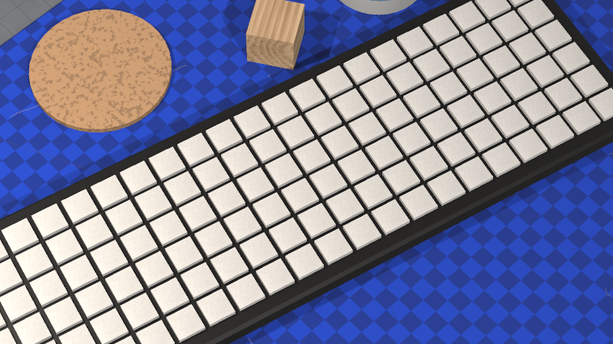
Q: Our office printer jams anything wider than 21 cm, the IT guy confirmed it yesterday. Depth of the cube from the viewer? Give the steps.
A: Physical size ≈ 3.5 cm
Edge pixels: (248, 26), (302, 37)
Size in pixels = √((302 - 248)² + (37 - 26)²) = 55 px
Focal length ≈ 1580 px
Distance from the camera = focal length · physical size / size in pixels = 1580 · 3.5 / 55 = 100.5 cm
